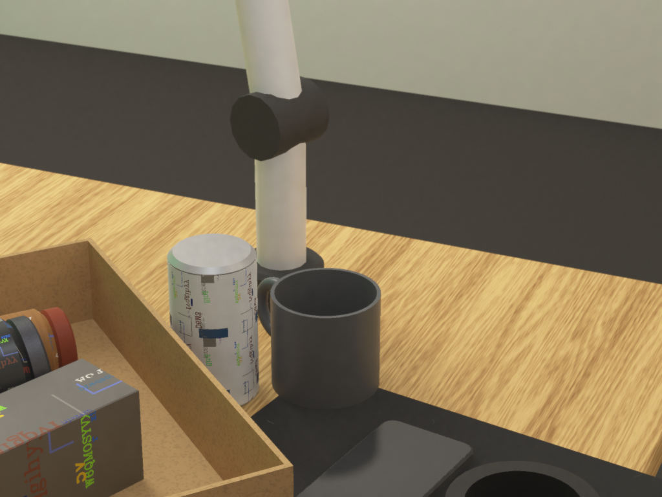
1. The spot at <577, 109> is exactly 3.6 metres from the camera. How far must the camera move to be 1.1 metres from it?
2.5 metres
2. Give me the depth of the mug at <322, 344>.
1.231 metres
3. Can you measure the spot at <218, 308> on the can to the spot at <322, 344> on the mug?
0.085 metres
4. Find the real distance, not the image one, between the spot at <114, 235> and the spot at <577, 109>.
2.213 metres
